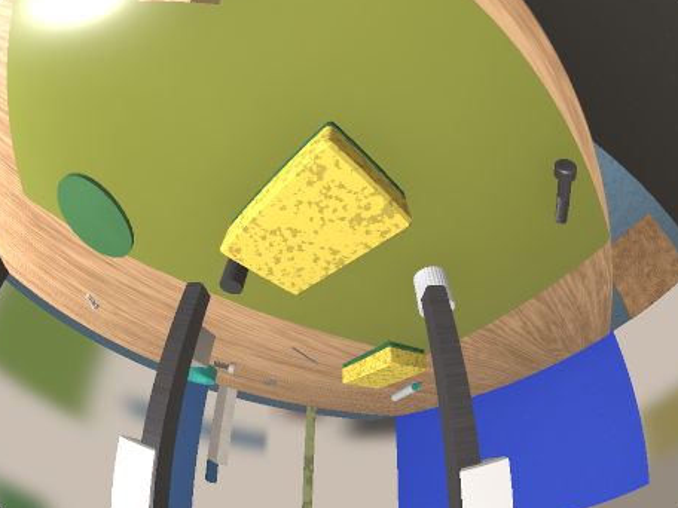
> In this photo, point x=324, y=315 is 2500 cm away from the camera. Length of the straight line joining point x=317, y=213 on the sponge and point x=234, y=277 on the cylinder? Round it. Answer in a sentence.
They're about 8 cm apart.
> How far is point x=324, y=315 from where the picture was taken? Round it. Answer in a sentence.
About 25 cm, going by the photo. Is 2500 cm a typo?
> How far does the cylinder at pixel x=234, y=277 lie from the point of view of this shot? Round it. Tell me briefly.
Approximately 17 cm.
